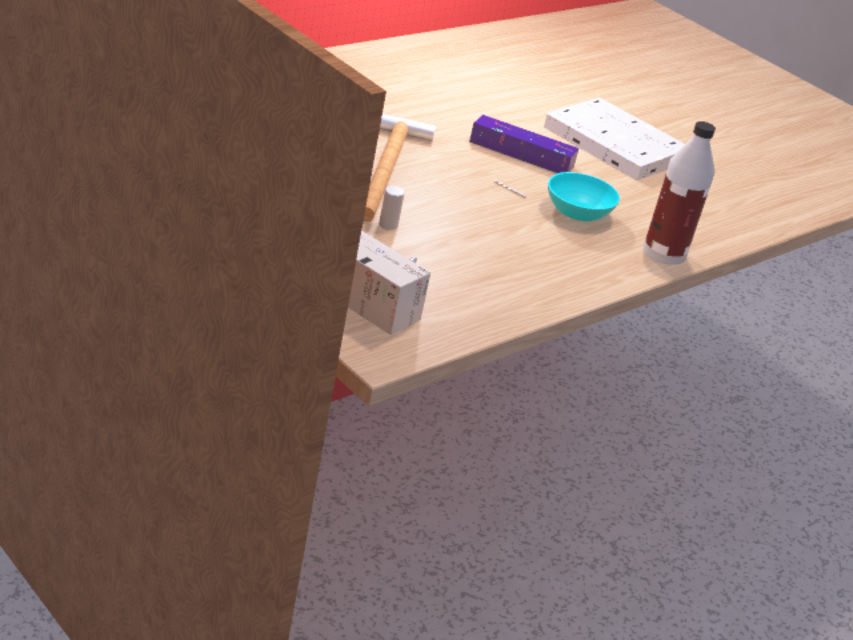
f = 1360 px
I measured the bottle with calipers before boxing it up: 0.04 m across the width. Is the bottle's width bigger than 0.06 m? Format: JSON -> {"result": false}
